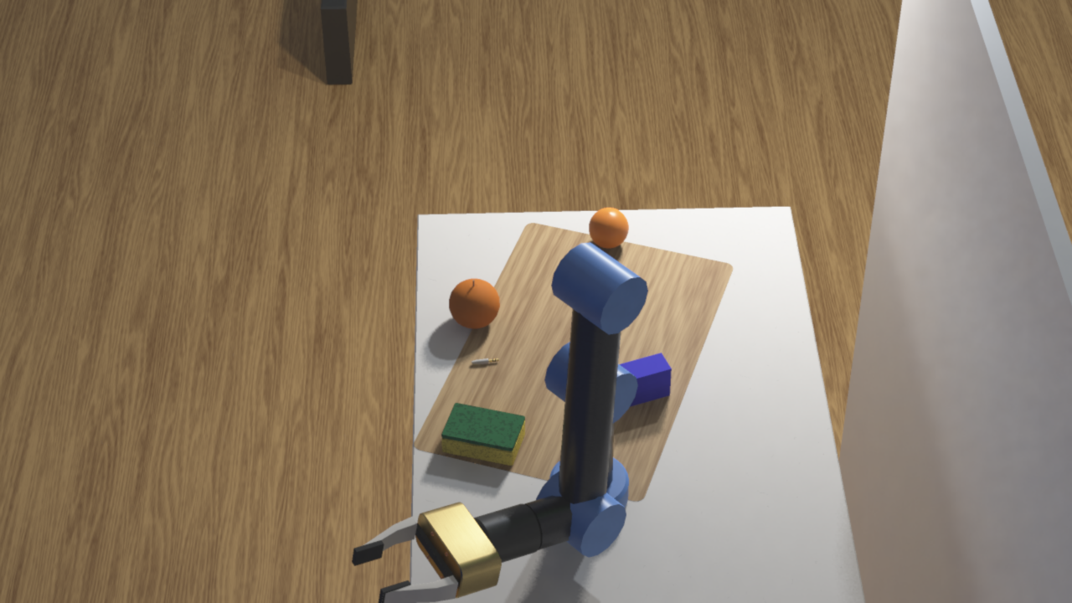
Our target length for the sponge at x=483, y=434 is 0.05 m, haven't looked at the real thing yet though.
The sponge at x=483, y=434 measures 0.07 m across.
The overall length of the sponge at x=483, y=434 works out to 0.1 m.
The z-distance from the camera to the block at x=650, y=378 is 2.63 m.
